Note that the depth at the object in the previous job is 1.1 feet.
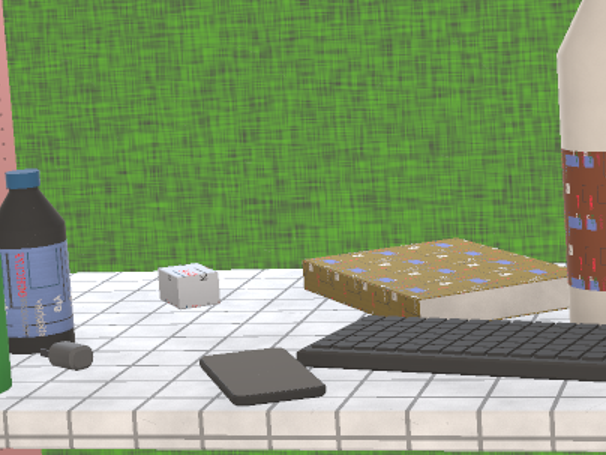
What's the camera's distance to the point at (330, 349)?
5.1 feet

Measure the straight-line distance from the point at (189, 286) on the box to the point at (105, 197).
1.9 feet

